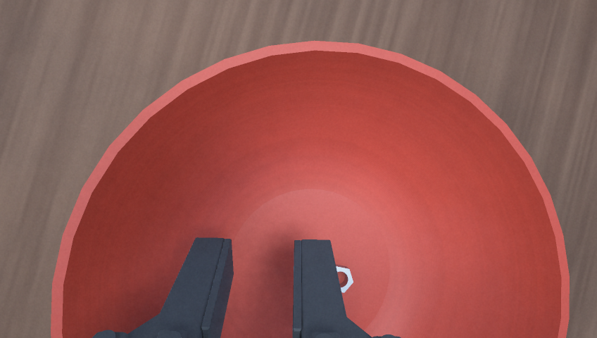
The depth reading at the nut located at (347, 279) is 0.16 m.
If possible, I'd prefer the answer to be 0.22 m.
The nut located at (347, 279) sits 0.16 m from the camera.
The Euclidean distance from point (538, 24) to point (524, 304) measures 0.12 m.
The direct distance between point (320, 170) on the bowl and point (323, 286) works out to 0.06 m.
